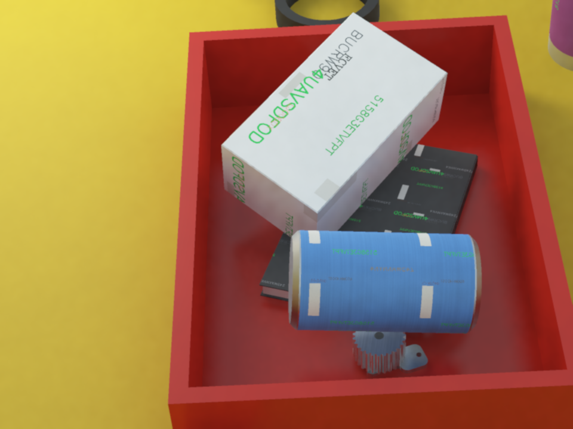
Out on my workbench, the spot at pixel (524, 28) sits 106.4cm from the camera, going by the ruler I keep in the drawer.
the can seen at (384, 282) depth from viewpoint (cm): 75.9
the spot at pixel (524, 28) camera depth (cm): 106.4
